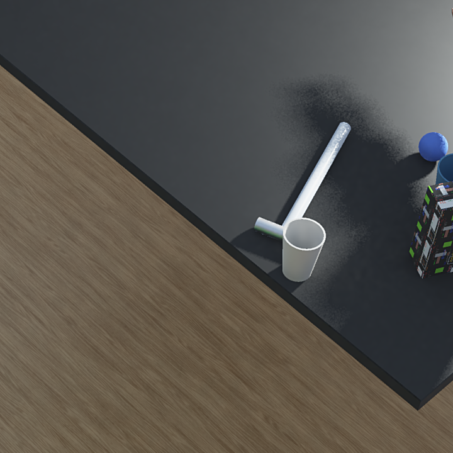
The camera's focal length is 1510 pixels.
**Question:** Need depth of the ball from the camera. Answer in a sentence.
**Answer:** Along the camera's viewing axis, the ball is 9.5 ft out.

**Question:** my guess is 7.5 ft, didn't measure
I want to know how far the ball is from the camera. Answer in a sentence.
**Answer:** Seen from the camera, the ball lies at a depth of 9.5 ft.

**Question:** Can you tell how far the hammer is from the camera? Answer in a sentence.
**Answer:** The depth of the hammer is 9.3 ft.

